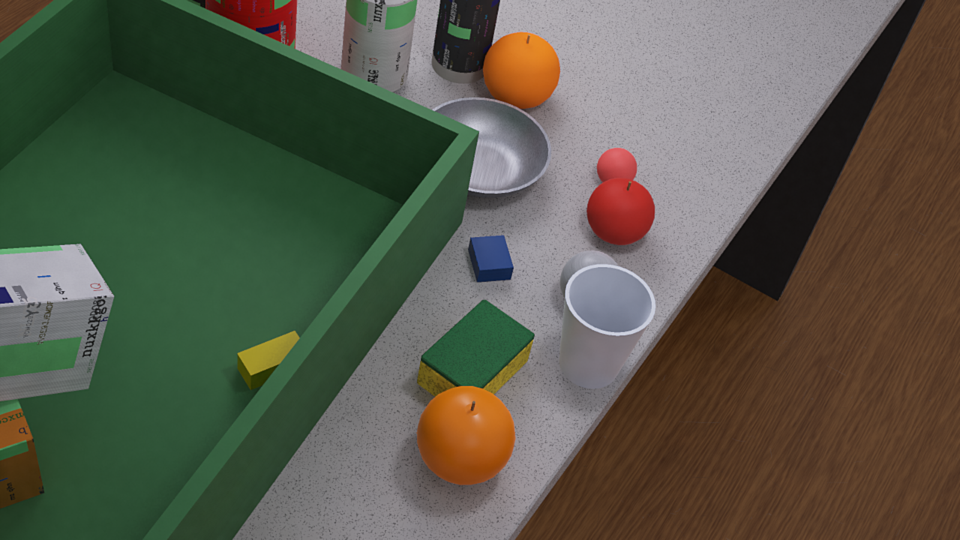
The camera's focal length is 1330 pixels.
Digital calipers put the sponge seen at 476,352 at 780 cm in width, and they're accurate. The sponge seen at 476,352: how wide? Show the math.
780 cm can't be right, so I'll go by the picture.
Distance from the camera ≈ 112.2 cm
Endpoints: (449, 331), (501, 385)
Apparent size = √((501 − 449)² + (385 − 331)²) = 75 px
Physical size = distance from the camera × apparent size / focal length = 112.2 × 75 / 1330 = 6.3 cm
